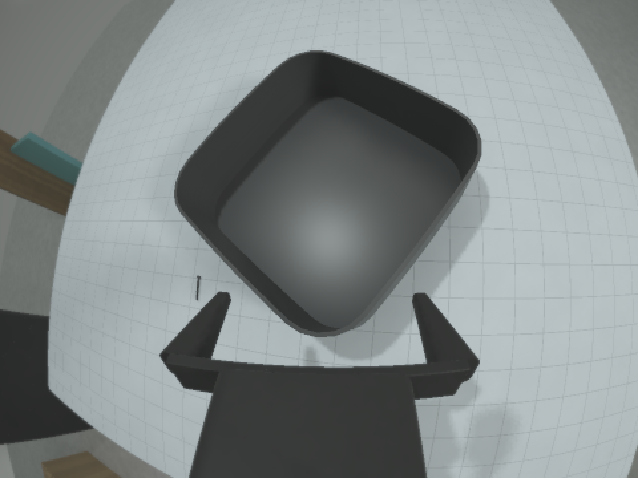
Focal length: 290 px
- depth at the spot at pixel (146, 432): 26.8 cm.
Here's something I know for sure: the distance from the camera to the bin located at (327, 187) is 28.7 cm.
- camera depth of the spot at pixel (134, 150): 39.2 cm.
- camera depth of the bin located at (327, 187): 28.7 cm.
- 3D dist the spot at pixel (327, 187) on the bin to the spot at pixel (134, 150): 33.6 cm.
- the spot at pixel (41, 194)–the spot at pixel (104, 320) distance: 204.8 cm.
